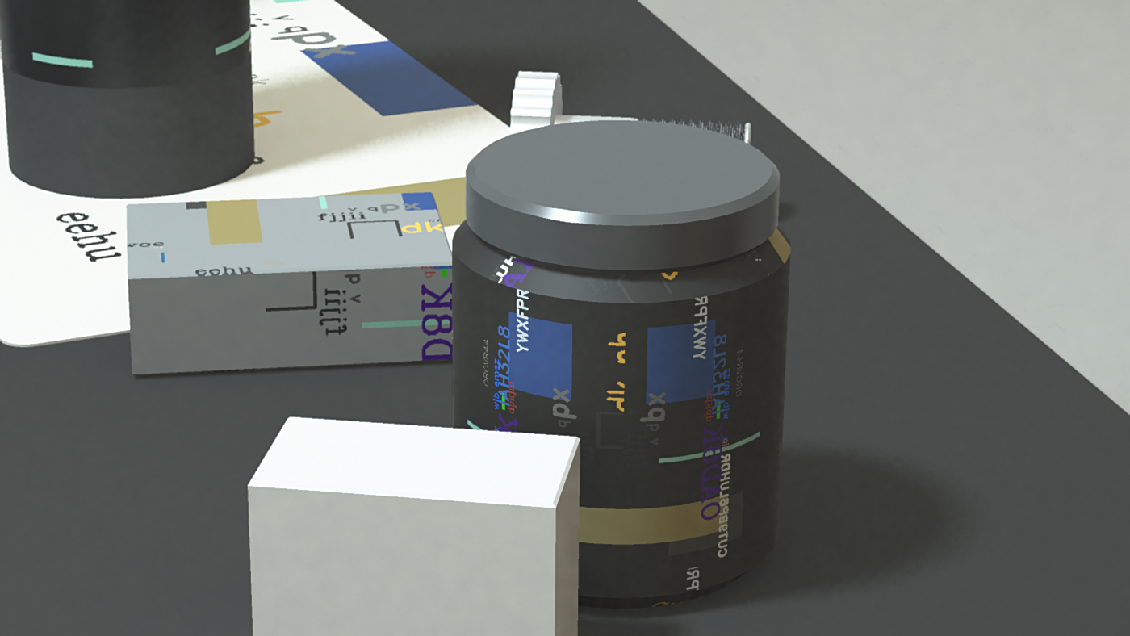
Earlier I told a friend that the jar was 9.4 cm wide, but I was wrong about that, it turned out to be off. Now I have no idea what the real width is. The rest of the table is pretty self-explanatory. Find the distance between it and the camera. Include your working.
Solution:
Physical size ~ 8.2 cm
Opposite edges: (453, 364), (785, 364)
Apparent size = 785 - 453 = 332 px
Focal length ~ 2810 px
Distance from the camera = focal length * physical size / apparent size = 2810 * 8.2 / 332 = 69.4 cm
